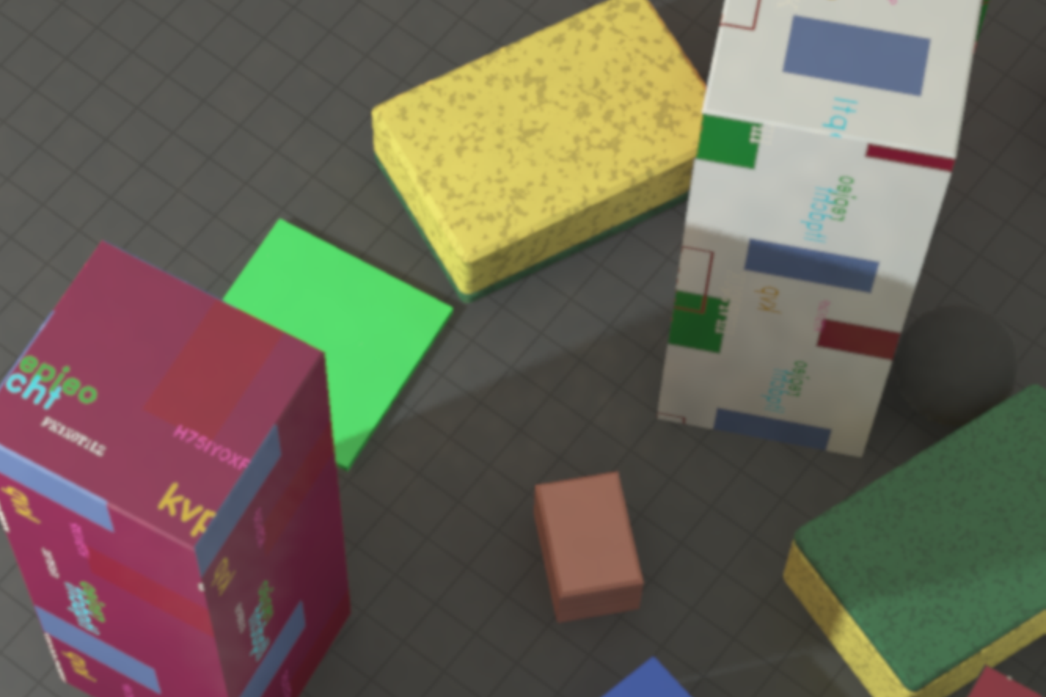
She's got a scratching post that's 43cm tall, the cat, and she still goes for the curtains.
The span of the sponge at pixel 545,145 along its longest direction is 11.7cm.
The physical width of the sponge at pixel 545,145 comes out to 7.9cm.
